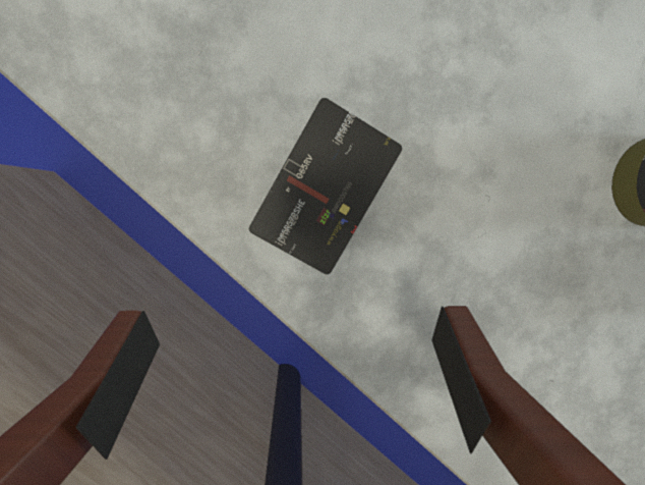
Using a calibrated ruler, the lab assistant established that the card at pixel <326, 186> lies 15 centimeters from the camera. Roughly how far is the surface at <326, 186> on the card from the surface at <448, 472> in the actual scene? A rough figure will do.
~90 centimeters.
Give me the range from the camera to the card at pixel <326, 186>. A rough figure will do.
15 centimeters.
